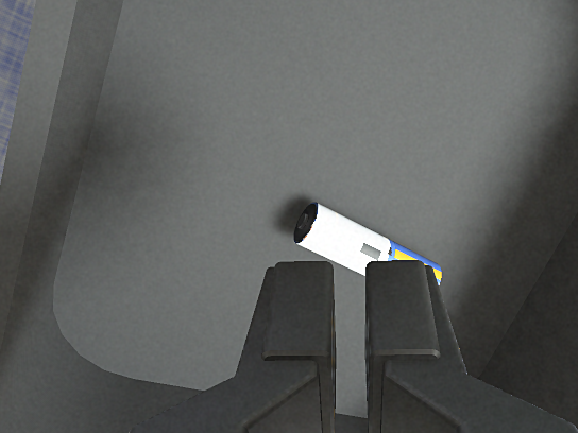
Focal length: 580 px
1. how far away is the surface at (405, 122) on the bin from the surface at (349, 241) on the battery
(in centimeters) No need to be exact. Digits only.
4
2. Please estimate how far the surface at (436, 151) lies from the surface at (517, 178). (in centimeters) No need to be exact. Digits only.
3
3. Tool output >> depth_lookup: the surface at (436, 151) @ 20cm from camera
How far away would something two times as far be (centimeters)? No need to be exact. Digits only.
40
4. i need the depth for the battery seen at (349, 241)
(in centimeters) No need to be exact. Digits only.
20
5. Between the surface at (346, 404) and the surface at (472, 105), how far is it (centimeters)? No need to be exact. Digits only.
14
